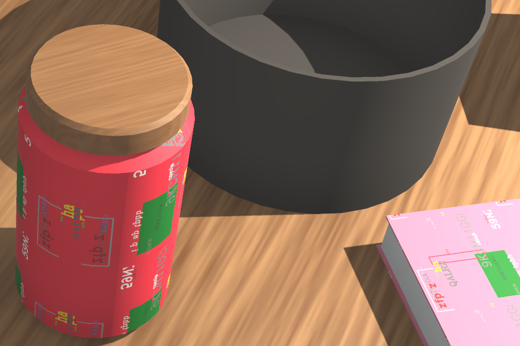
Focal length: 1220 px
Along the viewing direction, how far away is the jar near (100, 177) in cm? About 48.9cm
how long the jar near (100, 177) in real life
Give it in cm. About 14.6cm
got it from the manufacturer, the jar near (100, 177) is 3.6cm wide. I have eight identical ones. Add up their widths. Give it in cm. 28.8cm
